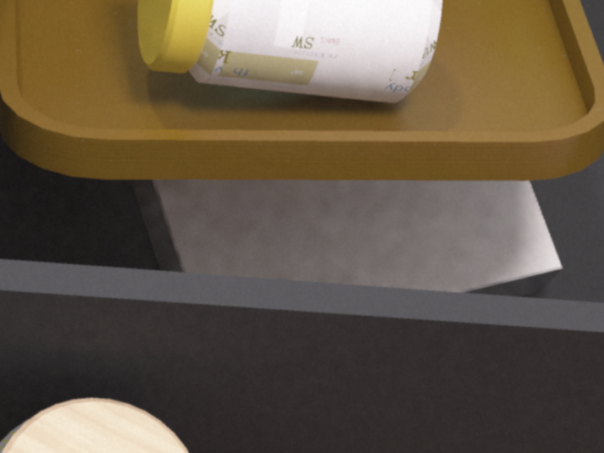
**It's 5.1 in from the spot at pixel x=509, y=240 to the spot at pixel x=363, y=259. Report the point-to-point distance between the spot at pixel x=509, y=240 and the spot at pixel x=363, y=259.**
5.1 in

